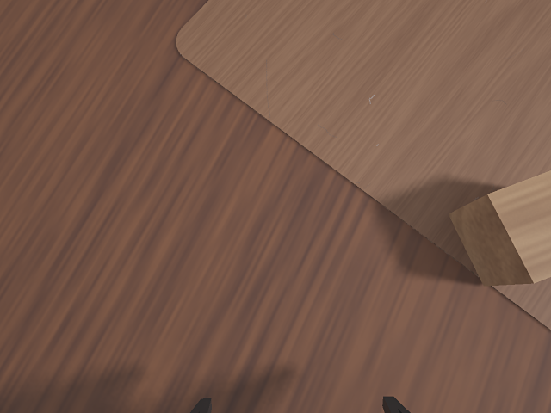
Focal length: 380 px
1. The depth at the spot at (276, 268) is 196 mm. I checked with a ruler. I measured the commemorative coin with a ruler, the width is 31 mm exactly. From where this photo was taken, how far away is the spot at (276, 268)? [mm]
196
